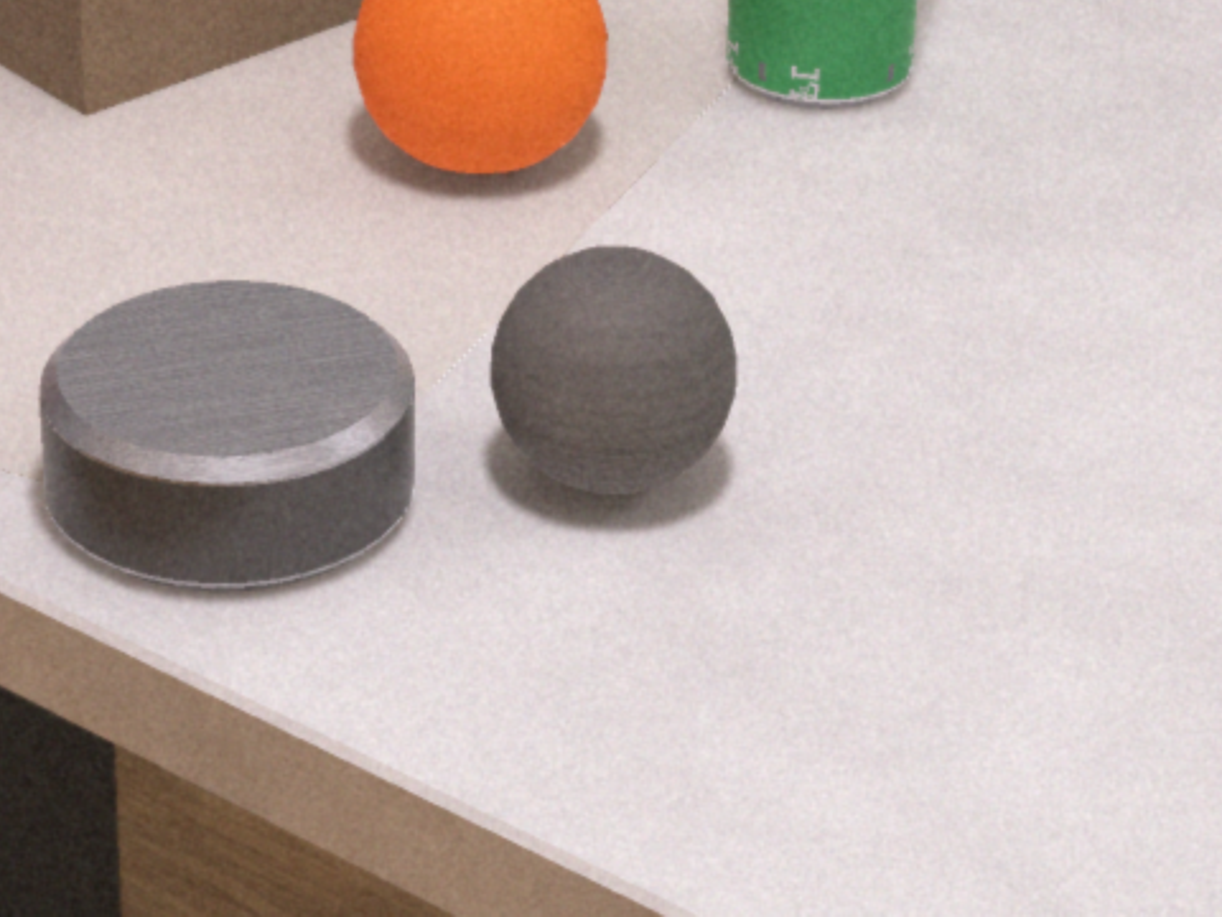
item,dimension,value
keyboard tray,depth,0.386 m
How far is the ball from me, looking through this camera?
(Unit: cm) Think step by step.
True span ≈ 5.5 cm
Edge pixels: (492, 369), (737, 369)
Span in the image = 737 − 492 = 245 px
Focal length ≈ 3550 px
Distance from the camera = focal length × true span / span in the image = 3550 × 5.5 / 245 = 79.7 cm
